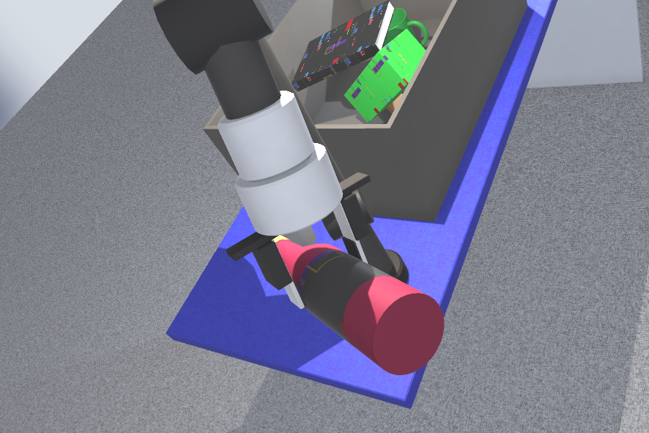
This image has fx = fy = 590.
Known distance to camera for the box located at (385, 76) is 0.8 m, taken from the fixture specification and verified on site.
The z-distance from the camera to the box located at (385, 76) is 0.8 m.
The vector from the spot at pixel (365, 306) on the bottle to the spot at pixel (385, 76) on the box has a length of 0.54 m.
